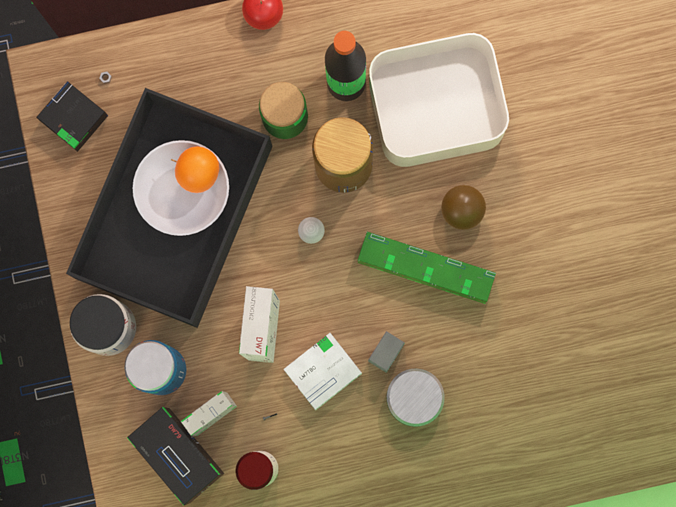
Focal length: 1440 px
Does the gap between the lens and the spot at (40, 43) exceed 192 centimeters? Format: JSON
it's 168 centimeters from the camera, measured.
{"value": false}

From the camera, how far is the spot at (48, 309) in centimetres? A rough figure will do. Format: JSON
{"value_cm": 221}

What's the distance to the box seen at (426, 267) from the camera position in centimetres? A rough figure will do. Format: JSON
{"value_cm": 161}

